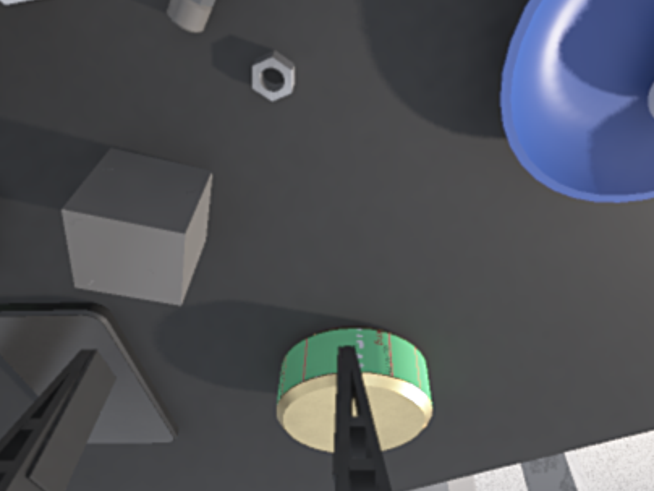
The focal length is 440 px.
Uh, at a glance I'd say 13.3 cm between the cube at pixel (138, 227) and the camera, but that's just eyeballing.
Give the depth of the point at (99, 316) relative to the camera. 23.4 cm.
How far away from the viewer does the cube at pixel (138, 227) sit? 15 cm.
